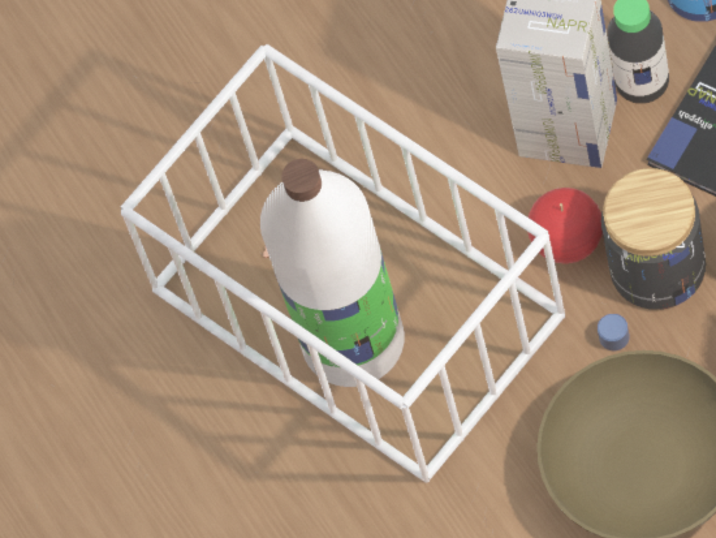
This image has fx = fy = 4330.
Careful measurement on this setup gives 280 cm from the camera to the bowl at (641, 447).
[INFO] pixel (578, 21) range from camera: 277 cm.
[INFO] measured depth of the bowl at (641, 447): 280 cm.
